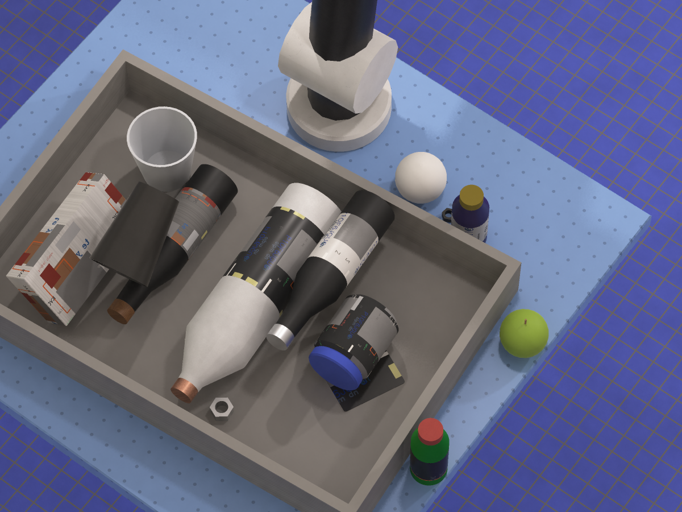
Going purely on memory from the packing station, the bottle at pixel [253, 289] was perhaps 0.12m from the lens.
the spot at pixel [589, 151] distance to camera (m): 3.96
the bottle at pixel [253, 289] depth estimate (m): 3.04
